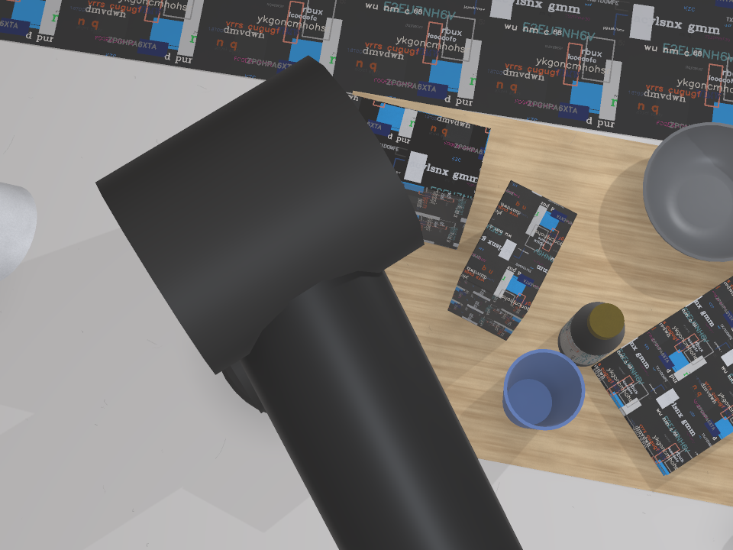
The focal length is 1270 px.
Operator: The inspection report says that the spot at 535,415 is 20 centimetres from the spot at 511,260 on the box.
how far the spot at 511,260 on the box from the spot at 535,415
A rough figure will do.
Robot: 20 centimetres
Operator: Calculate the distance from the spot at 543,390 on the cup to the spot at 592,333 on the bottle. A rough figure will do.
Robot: 12 centimetres
